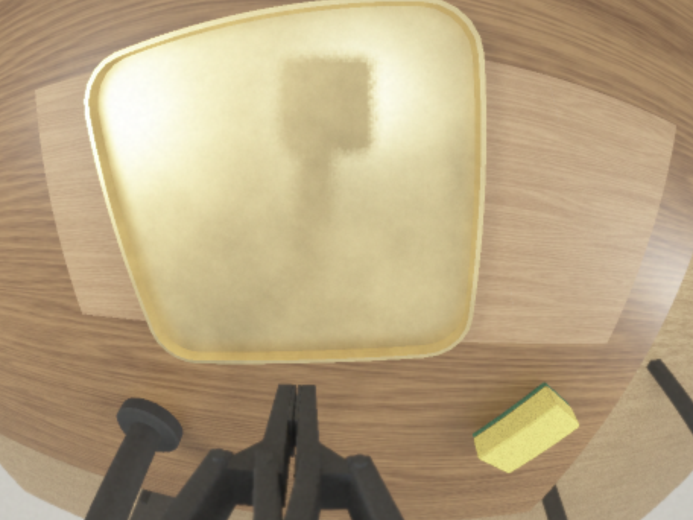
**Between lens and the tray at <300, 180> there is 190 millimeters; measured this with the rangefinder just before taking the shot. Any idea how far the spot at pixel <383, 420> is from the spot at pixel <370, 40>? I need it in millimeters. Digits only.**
268

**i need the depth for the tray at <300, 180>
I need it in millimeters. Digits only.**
190

